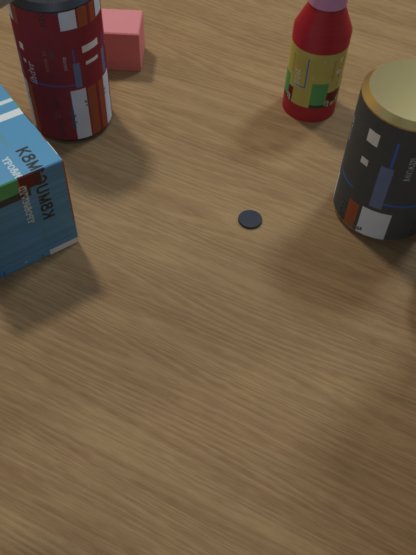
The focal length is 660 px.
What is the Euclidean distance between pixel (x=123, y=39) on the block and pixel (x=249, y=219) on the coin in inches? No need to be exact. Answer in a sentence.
Going straight from pixel (x=123, y=39) on the block to pixel (x=249, y=219) on the coin covers 8 in.
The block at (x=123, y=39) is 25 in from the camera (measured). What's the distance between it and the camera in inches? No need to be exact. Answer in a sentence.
The distance from the camera to the block at (x=123, y=39) is 25 in.
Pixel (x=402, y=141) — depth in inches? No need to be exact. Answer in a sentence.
Pixel (x=402, y=141) sits 18 in from the camera.
